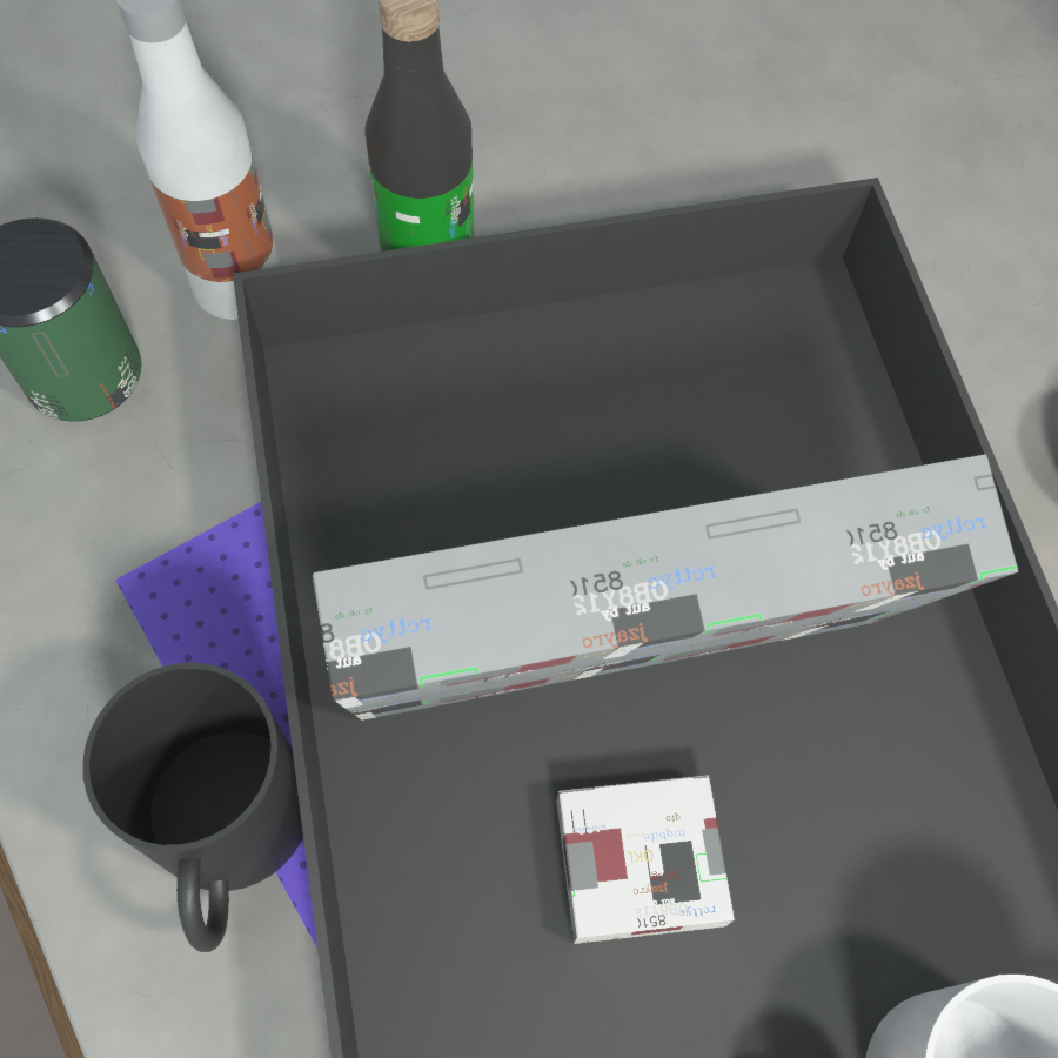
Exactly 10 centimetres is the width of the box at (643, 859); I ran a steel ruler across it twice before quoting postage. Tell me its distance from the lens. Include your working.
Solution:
Physical size = 10.0 cm, as given
Endpoints: (564, 867), (720, 849)
Apparent size = sqrt((720 - 564)^2 + (867 - 849)^2) = 157 px
Focal length ≈ 1210 px
Depth = focal length * physical size / apparent size = 1210 * 10.0 / 157 = 77.1 cm
